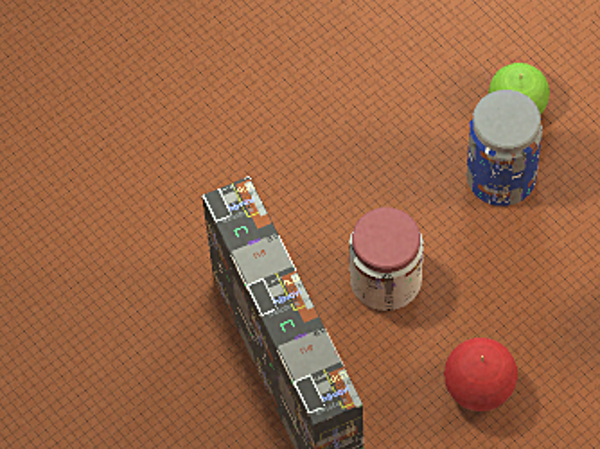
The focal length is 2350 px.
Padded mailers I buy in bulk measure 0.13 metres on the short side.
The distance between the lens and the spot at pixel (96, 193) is 2.68 metres.
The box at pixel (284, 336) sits 2.38 metres from the camera.
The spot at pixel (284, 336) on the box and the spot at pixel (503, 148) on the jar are 0.35 metres apart.
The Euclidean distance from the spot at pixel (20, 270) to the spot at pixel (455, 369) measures 0.51 metres.
